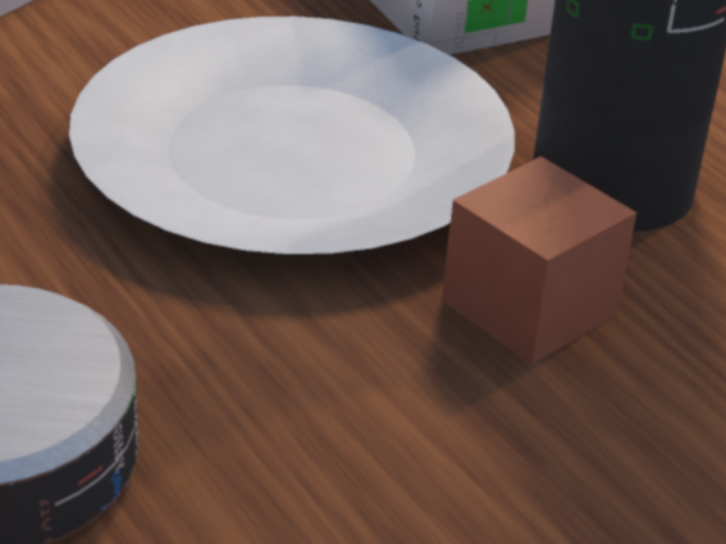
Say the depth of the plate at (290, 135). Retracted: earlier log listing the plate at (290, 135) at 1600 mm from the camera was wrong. 616 mm.
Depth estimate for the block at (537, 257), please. 501 mm.
